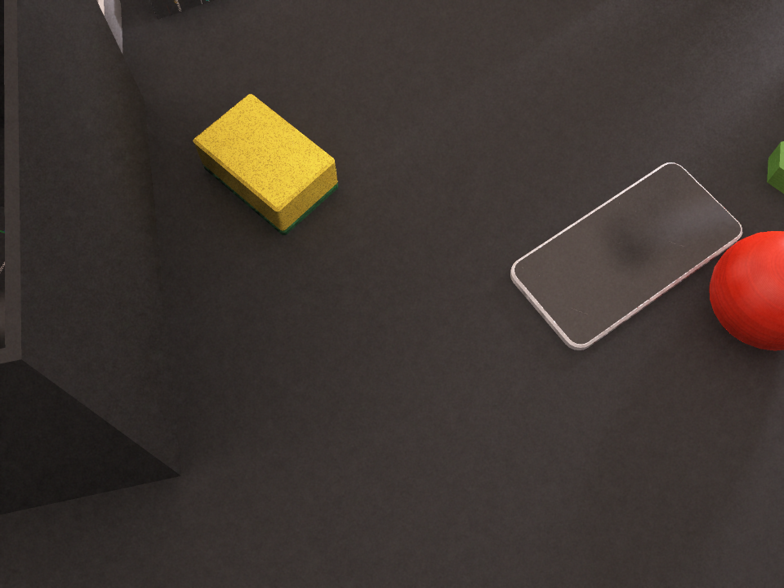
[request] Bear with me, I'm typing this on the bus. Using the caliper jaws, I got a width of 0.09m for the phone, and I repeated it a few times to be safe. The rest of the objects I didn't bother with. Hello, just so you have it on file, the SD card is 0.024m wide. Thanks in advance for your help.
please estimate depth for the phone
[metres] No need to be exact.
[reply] approximately 0.62m
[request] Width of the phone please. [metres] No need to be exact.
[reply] 0.09m
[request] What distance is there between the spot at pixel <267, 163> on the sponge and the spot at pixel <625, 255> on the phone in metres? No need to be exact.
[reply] approximately 0.3m
